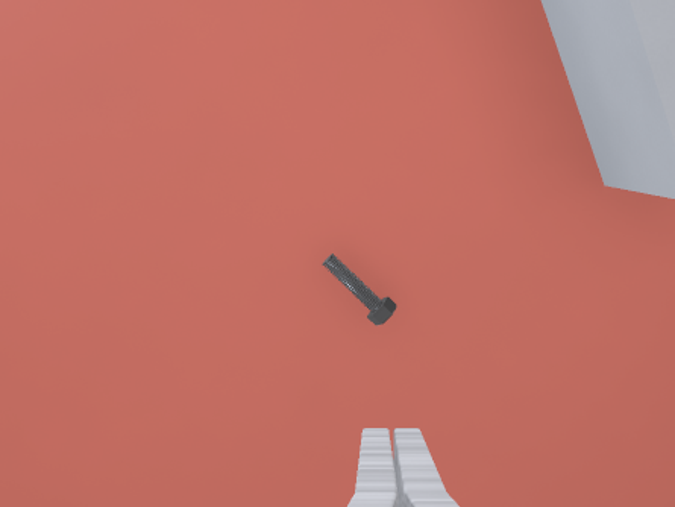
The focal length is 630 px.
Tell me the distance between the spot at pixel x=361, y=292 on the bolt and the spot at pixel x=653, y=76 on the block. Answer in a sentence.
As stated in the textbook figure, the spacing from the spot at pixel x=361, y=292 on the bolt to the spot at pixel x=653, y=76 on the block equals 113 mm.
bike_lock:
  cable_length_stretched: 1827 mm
A straight line from the spot at pixel x=361, y=292 on the bolt to the spot at pixel x=653, y=76 on the block would be 113 mm long.

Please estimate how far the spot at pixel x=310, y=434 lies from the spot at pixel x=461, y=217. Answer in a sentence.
The segment joining the spot at pixel x=310, y=434 and the spot at pixel x=461, y=217 has a length of 101 mm.

